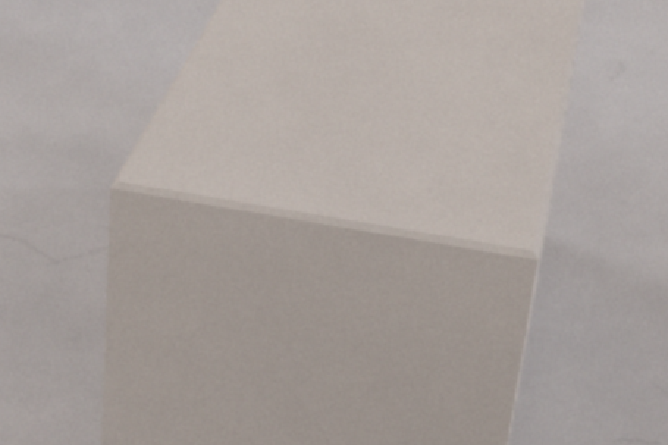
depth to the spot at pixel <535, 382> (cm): 36.4
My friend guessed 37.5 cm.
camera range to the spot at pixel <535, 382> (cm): 36.4
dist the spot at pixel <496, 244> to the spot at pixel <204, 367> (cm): 4.6
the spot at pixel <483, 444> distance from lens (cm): 26.6
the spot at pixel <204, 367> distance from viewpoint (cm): 26.9
